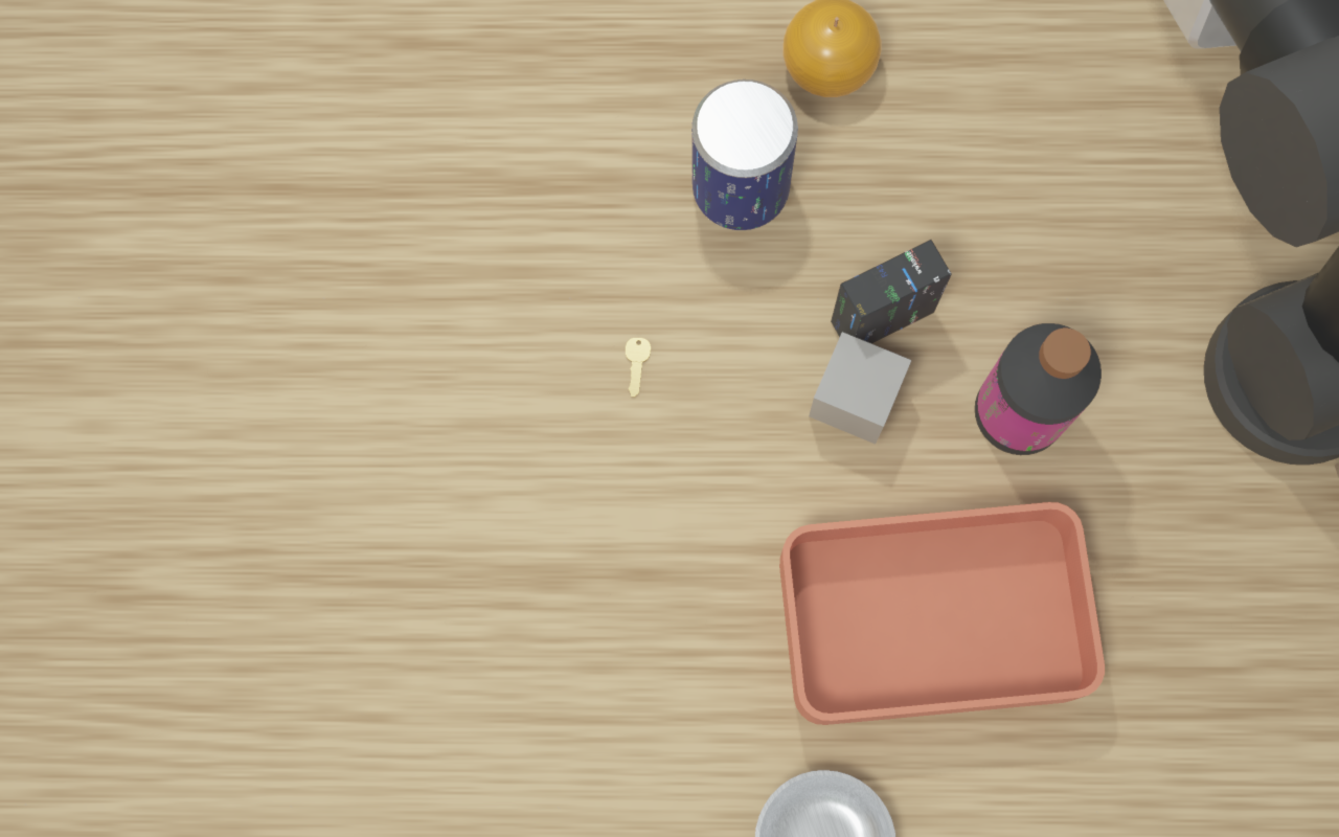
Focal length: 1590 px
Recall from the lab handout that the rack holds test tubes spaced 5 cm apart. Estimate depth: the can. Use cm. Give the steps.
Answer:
Physical size ~ 7.1 cm
Edge pixels: (691, 155), (794, 155)
Size in the image = 794 - 691 = 103 px
Distance = focal length * physical size / size in the image = 1590 * 7.1 / 103 = 109.6 cm
